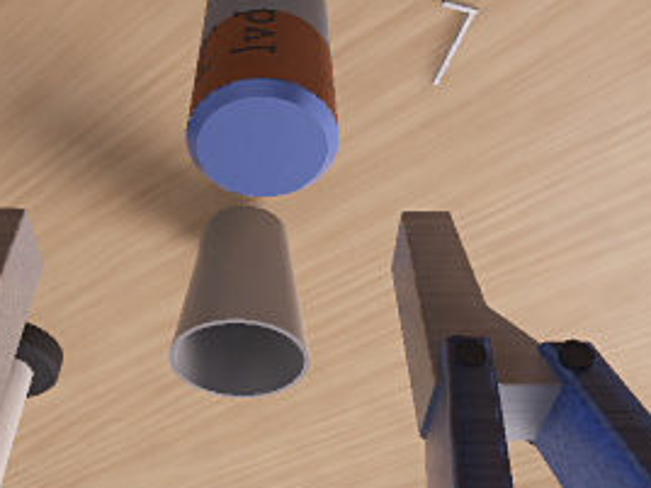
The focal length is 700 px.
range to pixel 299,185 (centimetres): 25
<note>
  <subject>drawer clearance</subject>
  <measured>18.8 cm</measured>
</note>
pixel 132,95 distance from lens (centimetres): 37.6
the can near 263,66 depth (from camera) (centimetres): 22.4
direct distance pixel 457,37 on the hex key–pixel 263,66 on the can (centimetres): 16.6
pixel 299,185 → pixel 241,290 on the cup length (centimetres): 15
